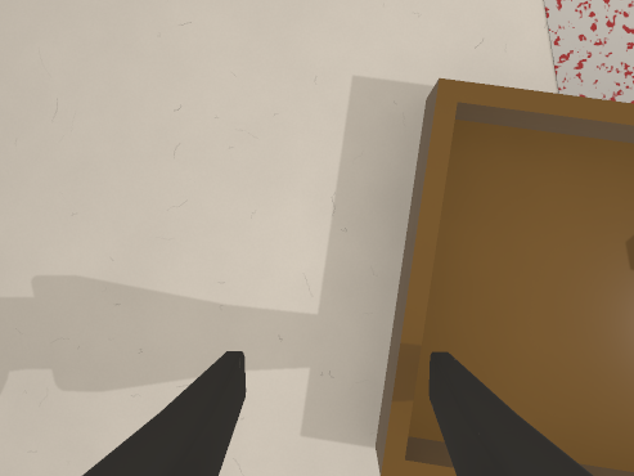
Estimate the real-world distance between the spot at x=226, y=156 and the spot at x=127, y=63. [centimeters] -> 4.9 cm
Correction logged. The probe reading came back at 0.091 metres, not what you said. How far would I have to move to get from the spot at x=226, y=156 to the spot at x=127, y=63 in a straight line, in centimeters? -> 9.1 cm
